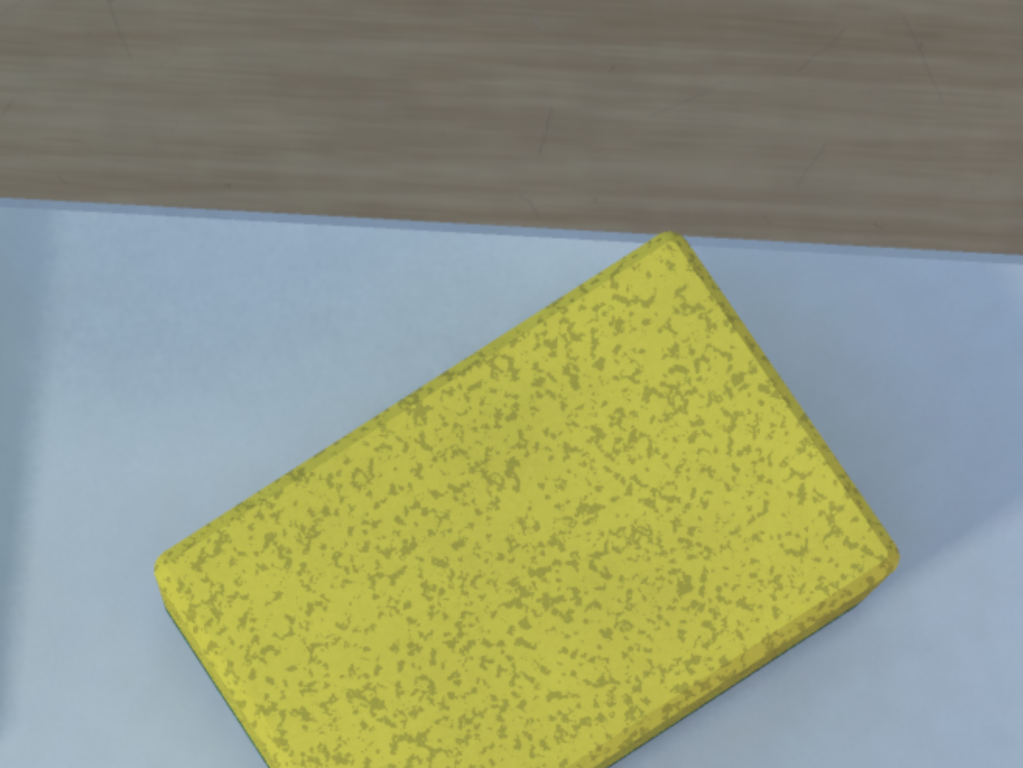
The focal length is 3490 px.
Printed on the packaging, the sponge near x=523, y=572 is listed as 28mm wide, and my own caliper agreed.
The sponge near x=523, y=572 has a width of 28mm.
